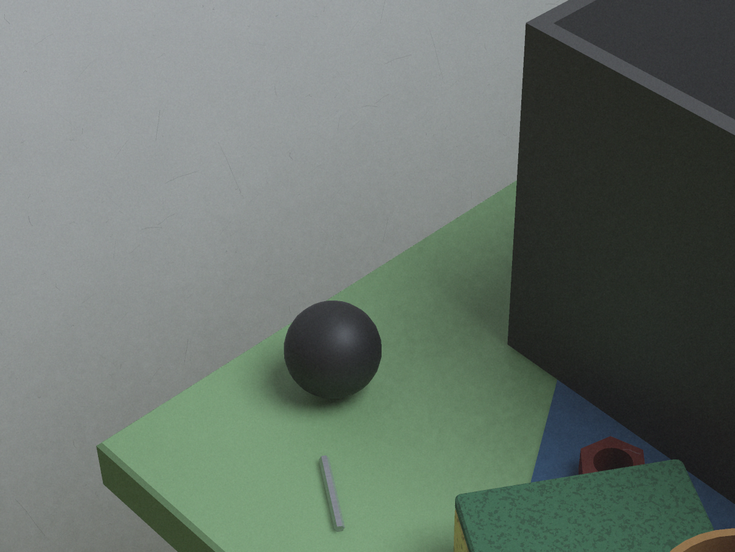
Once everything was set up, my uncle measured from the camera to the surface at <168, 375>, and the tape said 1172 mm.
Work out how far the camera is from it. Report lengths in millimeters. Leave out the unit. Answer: 1172
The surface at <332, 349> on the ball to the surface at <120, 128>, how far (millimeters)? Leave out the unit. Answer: 392
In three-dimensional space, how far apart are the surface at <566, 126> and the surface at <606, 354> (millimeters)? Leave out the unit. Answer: 105
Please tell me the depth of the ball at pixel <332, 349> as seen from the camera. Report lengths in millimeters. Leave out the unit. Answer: 674
